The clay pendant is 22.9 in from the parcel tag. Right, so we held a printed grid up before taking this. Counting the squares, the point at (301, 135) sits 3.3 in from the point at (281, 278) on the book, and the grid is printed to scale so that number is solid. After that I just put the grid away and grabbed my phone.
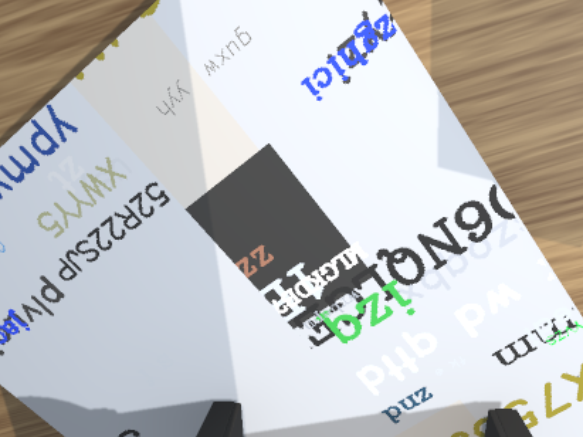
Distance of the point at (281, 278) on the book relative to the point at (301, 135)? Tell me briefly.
No need to estimate: it's 3.3 in.
